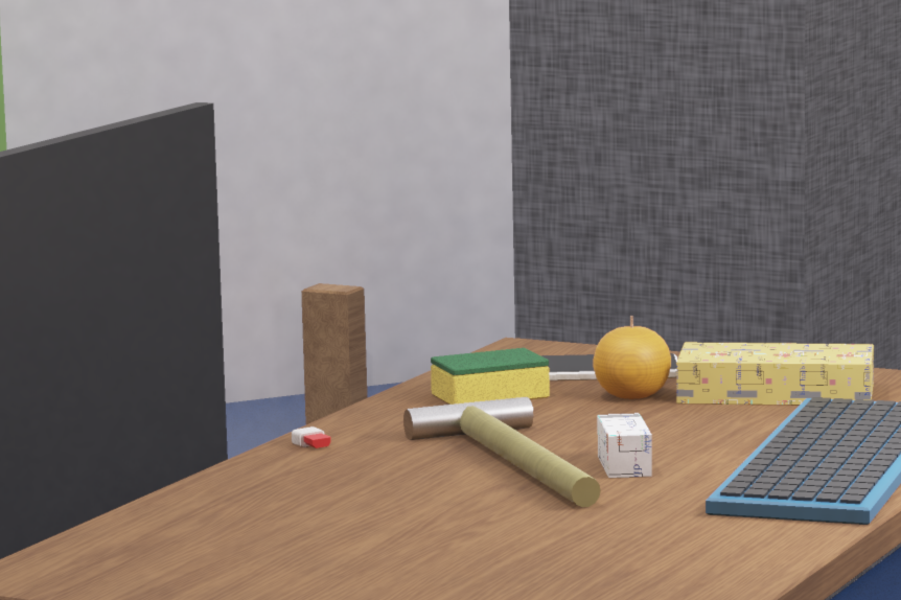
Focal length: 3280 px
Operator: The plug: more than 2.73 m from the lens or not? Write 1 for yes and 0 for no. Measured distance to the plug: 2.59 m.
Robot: 0
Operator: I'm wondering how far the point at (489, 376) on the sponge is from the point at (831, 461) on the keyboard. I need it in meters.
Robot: 0.38
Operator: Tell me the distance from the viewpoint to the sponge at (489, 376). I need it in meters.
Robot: 2.73
